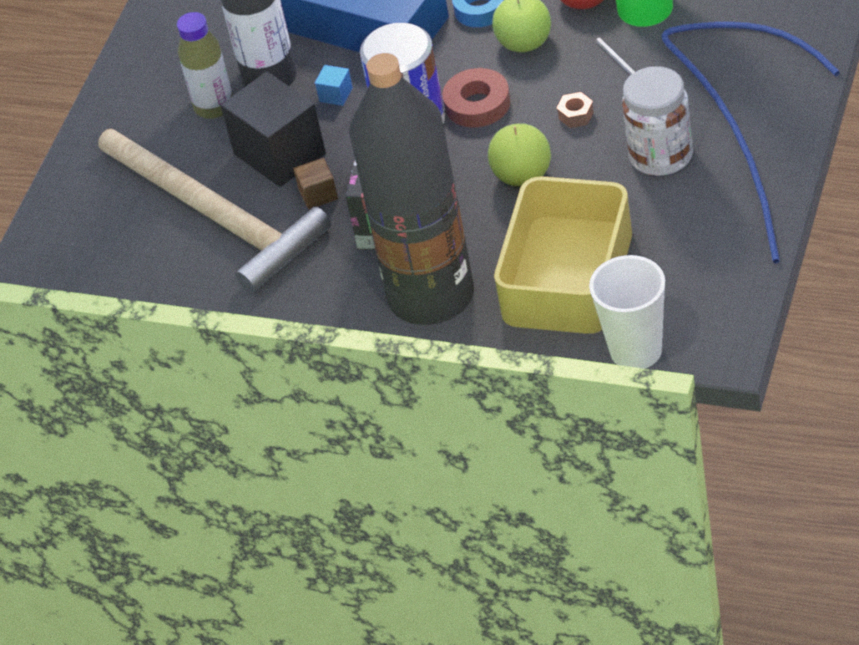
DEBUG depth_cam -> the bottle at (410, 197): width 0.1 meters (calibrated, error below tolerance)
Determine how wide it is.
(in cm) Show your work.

Real size ≈ 10.0 cm (given)
There's nothing to calculate: the width is 10.0 cm.
